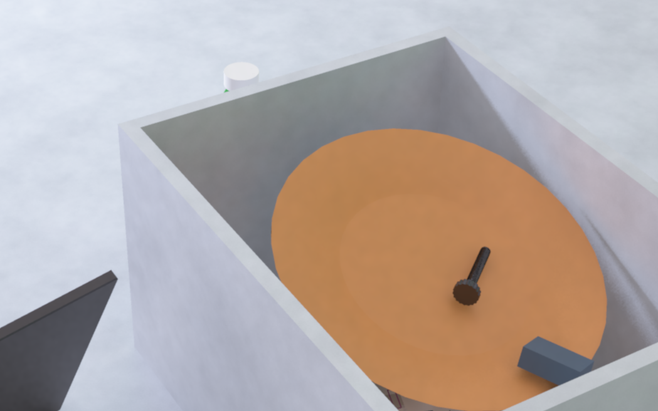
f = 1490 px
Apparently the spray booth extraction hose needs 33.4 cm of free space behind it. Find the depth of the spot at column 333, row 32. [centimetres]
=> ~166.2 cm
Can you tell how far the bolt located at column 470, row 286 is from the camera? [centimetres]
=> ~103.6 cm
